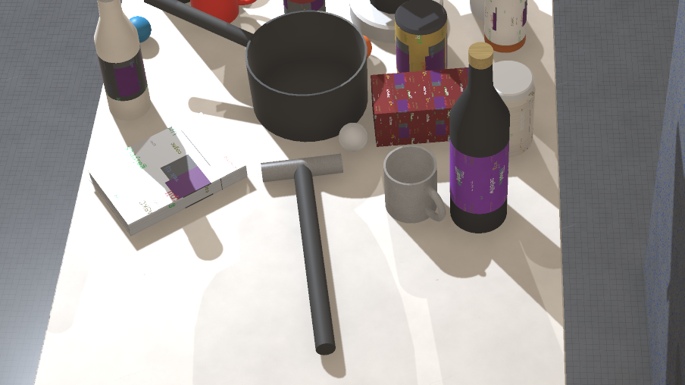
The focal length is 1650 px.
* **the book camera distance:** 2.24 metres
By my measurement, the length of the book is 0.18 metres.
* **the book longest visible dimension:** 0.18 metres
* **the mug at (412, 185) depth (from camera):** 2.09 metres
